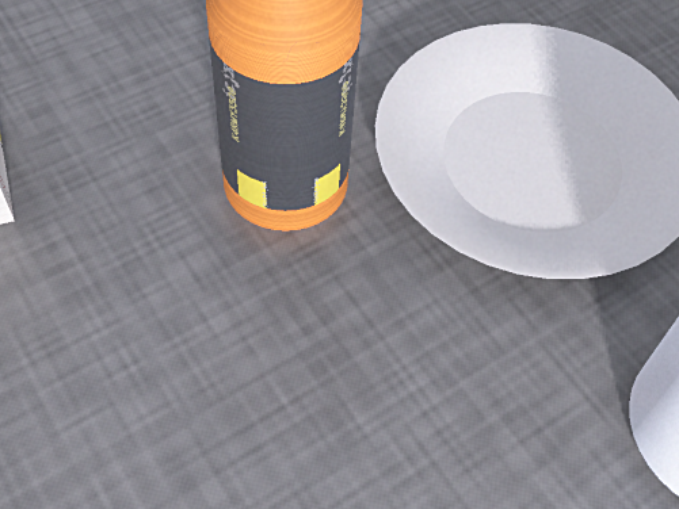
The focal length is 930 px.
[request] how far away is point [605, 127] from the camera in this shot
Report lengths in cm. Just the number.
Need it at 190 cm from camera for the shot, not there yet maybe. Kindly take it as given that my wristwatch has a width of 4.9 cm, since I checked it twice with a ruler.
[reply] 44.4
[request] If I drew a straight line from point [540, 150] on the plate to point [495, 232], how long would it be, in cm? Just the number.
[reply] 5.7
